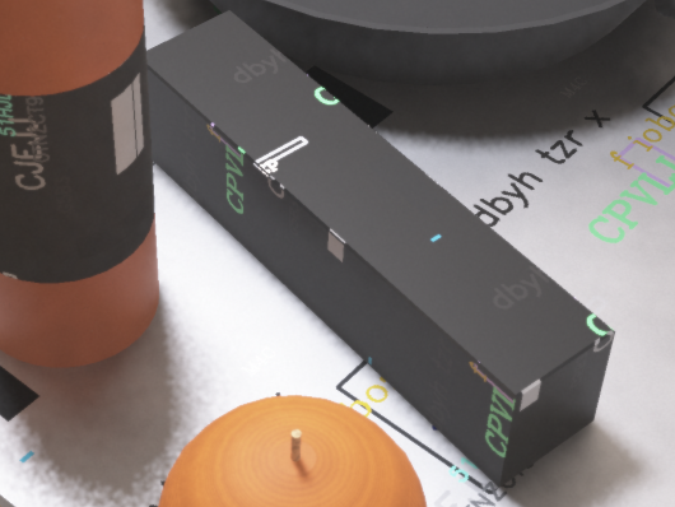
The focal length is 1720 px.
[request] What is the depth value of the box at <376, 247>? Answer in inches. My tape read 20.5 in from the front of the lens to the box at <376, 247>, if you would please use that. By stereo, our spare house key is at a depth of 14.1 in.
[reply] 20.5
